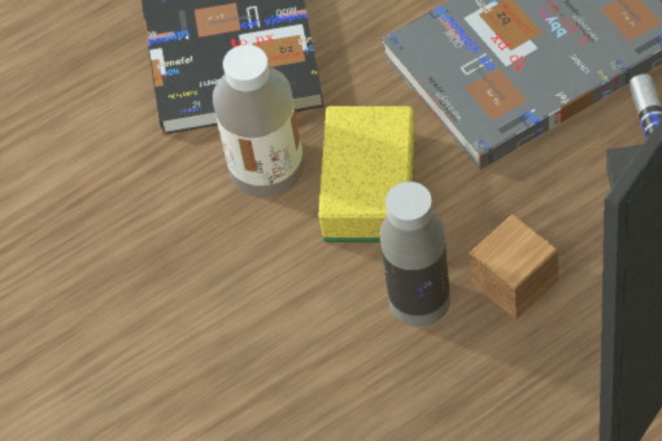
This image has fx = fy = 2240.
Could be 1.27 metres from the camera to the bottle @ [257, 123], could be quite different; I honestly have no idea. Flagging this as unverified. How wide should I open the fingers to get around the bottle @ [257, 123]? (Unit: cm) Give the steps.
Distance from the camera ≈ 156.8 cm
Edges: (220, 128), (295, 112)
Size in the image = √((295 - 220)² + (128 - 112)²) = 77 px
Real size = distance from the camera × size in the image / focal length = 156.8 × 77 / 2240 = 5.4 cm
